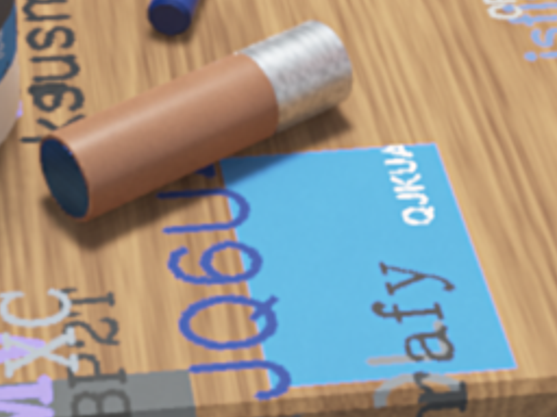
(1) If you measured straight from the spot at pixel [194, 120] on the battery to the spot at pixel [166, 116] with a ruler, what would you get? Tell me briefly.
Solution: roughly 6 mm
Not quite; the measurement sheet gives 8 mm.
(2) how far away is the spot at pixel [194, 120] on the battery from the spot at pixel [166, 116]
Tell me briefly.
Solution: From what you told me, 8 mm.
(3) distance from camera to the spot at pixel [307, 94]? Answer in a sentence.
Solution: The depth is 541 mm.
